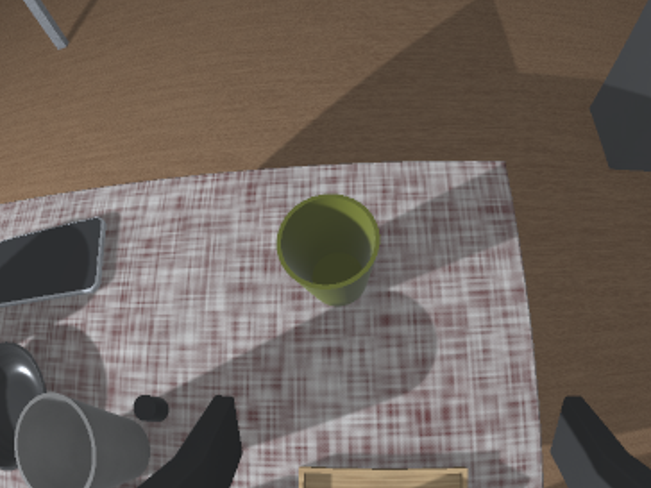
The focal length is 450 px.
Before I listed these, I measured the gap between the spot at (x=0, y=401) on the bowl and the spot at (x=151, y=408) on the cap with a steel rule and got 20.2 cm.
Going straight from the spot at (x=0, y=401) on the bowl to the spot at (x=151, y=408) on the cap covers 20.2 cm.
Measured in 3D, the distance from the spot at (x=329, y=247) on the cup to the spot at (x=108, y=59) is 220.7 cm.
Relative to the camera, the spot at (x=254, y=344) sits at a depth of 35.6 cm.
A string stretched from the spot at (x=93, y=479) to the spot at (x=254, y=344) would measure 16.8 cm.
